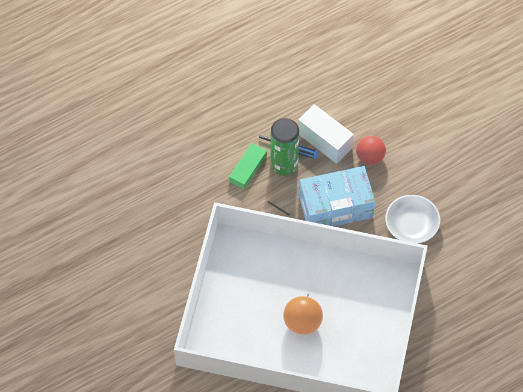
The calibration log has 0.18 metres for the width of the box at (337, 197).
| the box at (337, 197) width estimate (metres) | 0.18 |
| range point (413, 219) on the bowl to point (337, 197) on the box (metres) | 0.21 |
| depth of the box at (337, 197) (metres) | 3.98 |
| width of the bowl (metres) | 0.14 |
